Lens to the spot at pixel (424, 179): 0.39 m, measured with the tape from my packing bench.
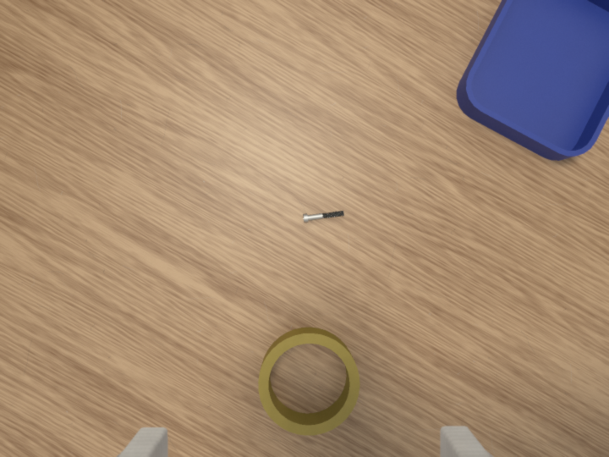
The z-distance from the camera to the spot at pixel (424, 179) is 0.39 m.
